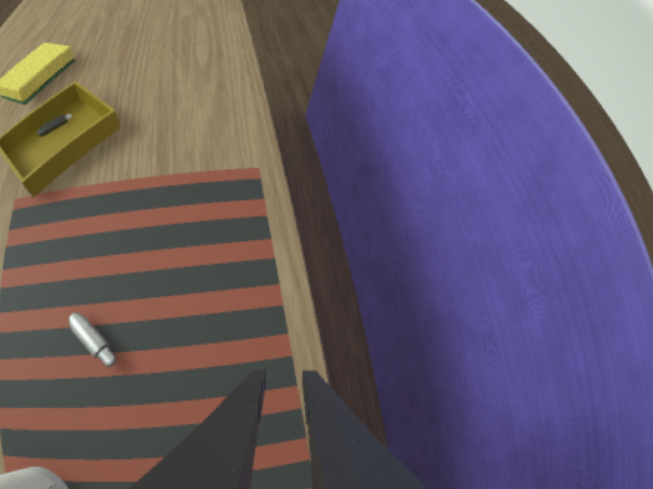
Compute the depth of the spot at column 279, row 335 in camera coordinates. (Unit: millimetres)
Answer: 265
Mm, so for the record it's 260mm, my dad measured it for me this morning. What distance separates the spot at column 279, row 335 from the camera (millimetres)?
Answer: 260
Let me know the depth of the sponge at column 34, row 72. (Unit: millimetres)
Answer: 280
